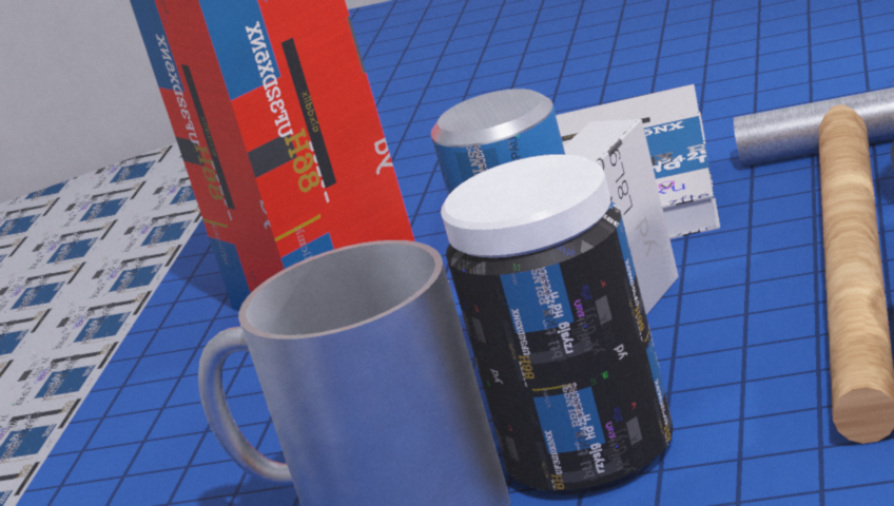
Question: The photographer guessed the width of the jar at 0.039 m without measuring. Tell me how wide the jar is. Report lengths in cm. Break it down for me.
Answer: Distance from the camera ≈ 78.3 cm
Edges: (472, 347), (643, 304)
Size in the image = √((643 − 472)² + (347 − 304)²) = 176 px
Focal length ≈ 1980 px
True size = distance from the camera × size in the image ÷ focal length = 78.3 × 176 ÷ 1980 = 7.0 cm
